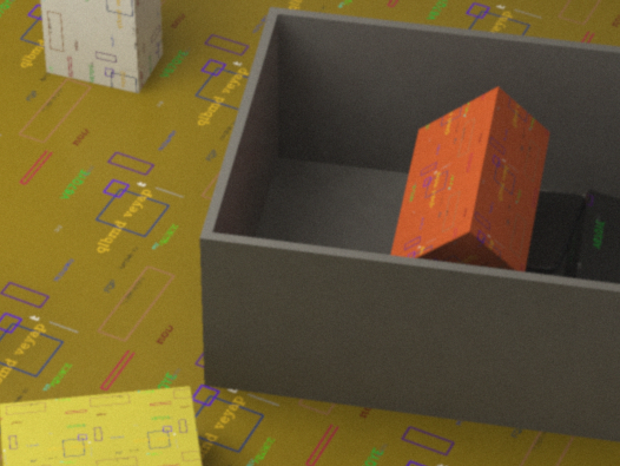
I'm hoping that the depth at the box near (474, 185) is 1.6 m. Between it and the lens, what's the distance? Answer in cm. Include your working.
True size: about 11.3 cm
Edge pixels: (412, 165), (539, 188)
Size in the image = sqrt((539 - 412)^2 + (188 - 165)^2) = 129 px
Focal length: about 2570 px
Distance = focal length * true size / size in the image = 2570 * 11.3 / 129 = 225.1 cm
